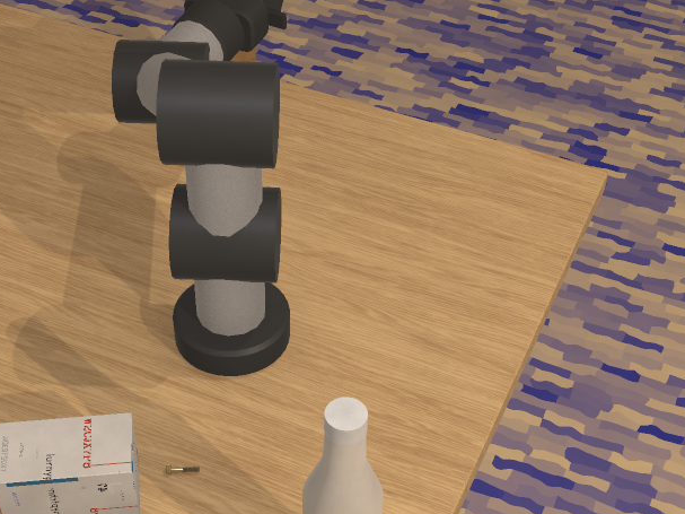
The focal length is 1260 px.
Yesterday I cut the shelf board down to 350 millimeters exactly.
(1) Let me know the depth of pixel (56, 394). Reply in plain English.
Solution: Relative to the camera, pixel (56, 394) sits at a depth of 1170 millimeters.
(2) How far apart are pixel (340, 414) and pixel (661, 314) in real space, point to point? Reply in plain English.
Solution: A string stretched from pixel (340, 414) to pixel (661, 314) would measure 1569 millimeters.
